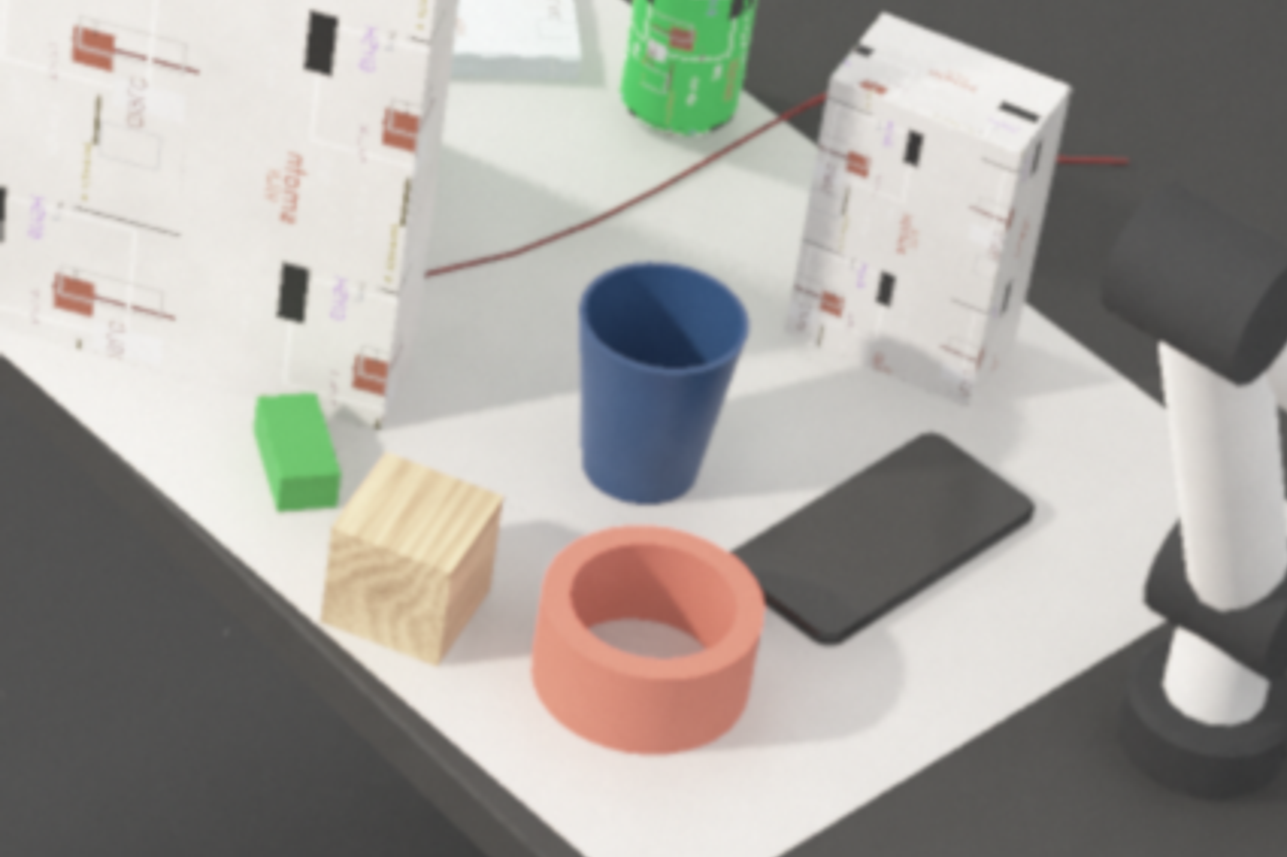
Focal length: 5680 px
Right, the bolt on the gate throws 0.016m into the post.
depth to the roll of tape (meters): 2.52
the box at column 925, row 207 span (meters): 0.17
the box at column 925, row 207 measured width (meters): 0.11
